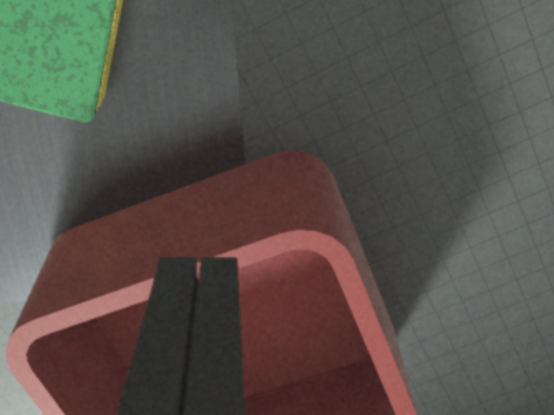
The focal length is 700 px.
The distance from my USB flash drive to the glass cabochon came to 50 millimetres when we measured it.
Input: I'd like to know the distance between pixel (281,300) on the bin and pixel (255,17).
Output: I'd say 127 millimetres.
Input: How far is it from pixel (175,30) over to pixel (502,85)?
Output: Around 128 millimetres.
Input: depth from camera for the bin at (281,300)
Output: Maybe 316 millimetres.
